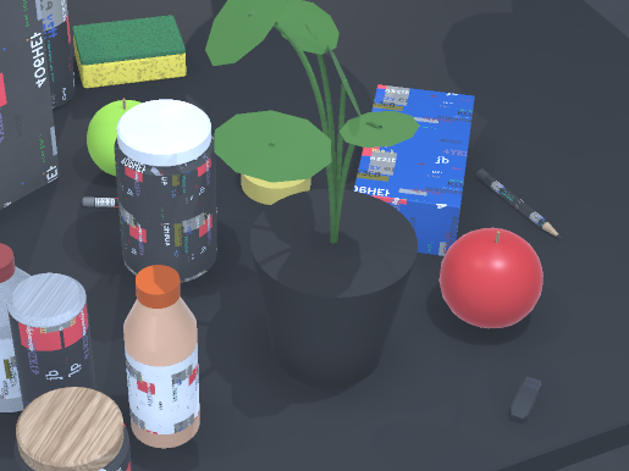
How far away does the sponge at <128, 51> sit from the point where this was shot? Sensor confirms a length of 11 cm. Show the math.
Actual size = 11.0 cm (given)
Edge pixels: (76, 57), (183, 45)
Apparent size = sqrt((183 - 76)**2 + (57 - 45)**2) = 108 px
Focal length ~ 1320 px
Distance from the camera = focal length * actual size / apparent size = 1320 * 11.0 / 108 = 134.4 cm
